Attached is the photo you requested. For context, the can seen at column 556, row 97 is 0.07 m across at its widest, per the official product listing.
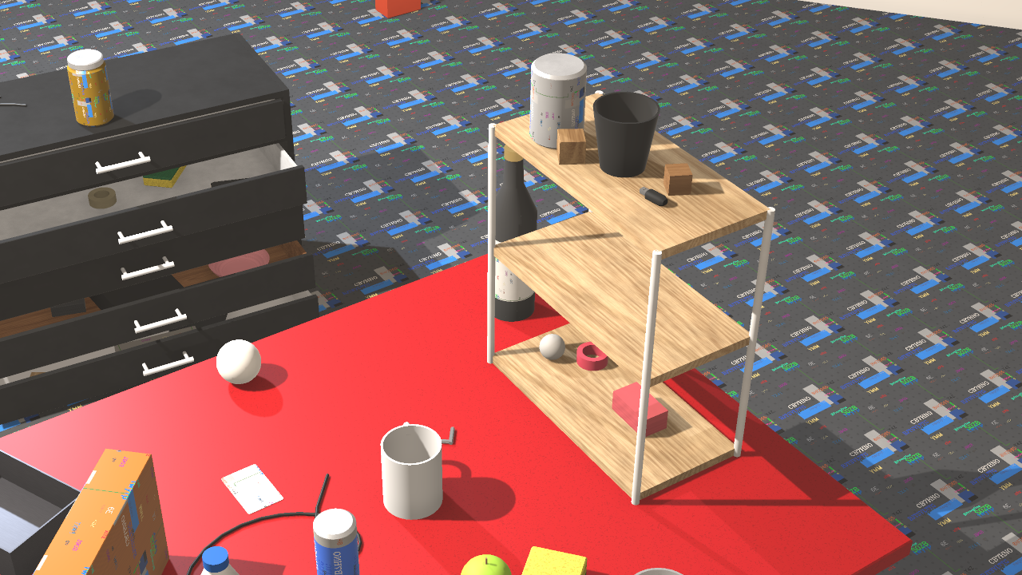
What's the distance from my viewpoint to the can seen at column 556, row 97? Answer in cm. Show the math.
Actual size ≈ 7.0 cm (given)
Edge pixels: (530, 100), (585, 102)
Size in pixels = sqrt((585 - 530)^2 + (102 - 100)^2) = 55 px
Focal length ≈ 1460 px
Distance = focal length * actual size / size in pixels = 1460 * 7.0 / 55 = 185.8 cm
